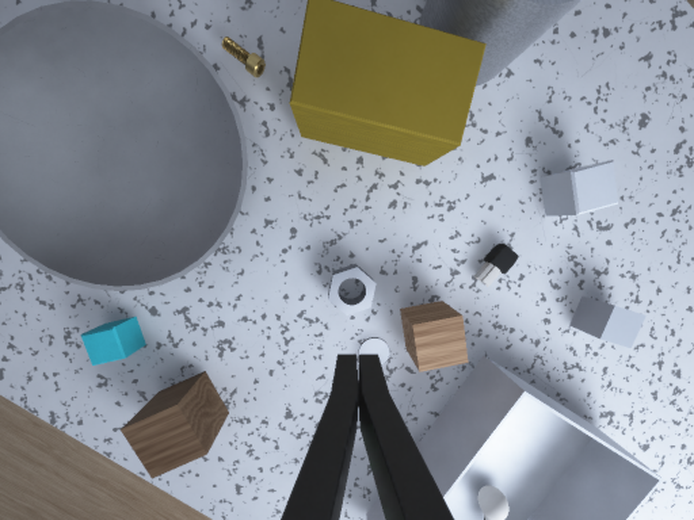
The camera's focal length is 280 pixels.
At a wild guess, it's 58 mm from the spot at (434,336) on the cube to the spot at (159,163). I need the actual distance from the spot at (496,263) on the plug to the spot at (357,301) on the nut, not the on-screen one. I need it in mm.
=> Approx. 110 mm.
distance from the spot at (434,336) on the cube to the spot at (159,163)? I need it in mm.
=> Approx. 226 mm.
